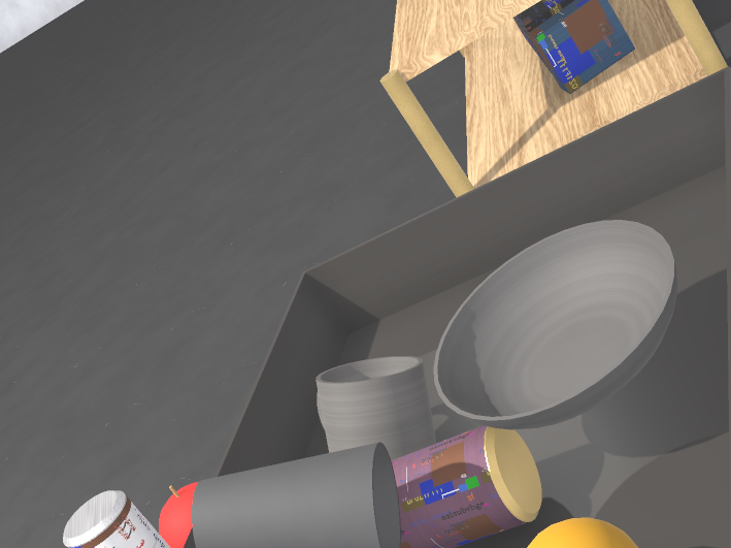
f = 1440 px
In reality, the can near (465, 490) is 6.4 centimeters wide.
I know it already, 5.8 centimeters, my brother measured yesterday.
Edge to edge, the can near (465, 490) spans 5.8 centimeters.
